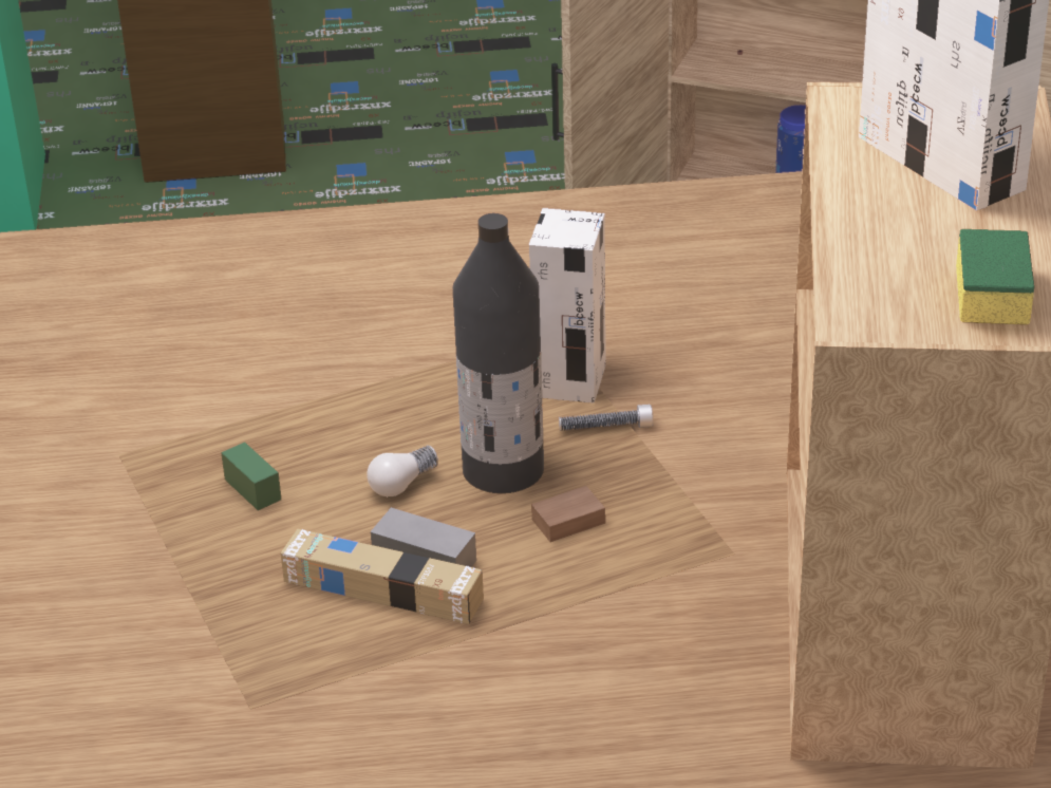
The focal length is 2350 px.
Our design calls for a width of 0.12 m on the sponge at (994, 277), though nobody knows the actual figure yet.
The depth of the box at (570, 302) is 2.53 m.
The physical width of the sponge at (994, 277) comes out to 0.06 m.
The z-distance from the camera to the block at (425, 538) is 2.38 m.
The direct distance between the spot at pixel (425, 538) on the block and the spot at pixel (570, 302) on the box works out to 0.33 m.
